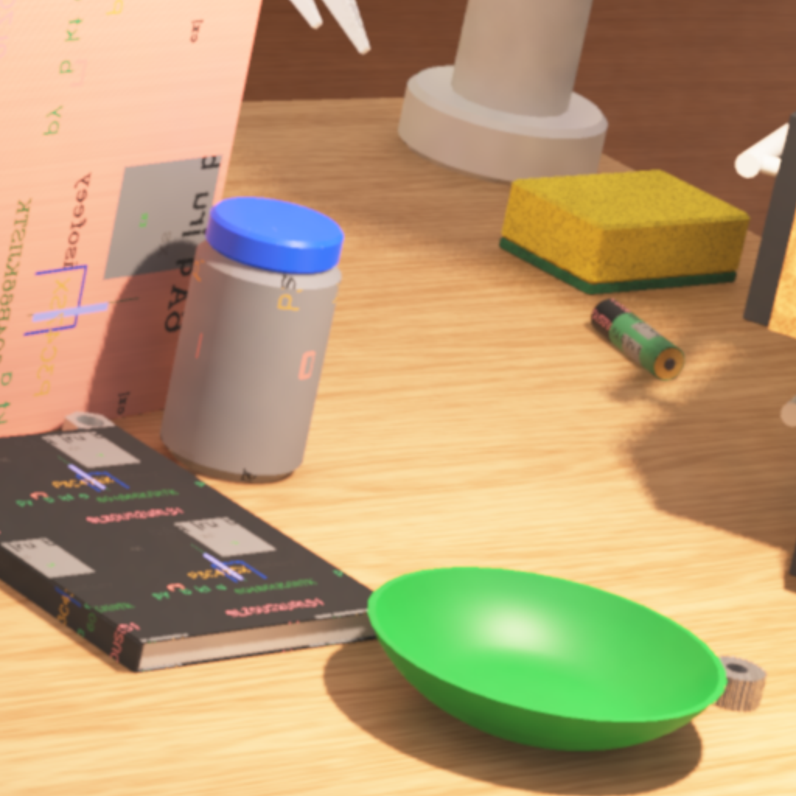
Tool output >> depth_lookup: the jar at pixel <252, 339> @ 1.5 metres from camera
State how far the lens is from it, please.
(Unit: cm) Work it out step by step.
Distance from the camera = 150.0 cm (your figure)
So the depth is 150.0 cm.
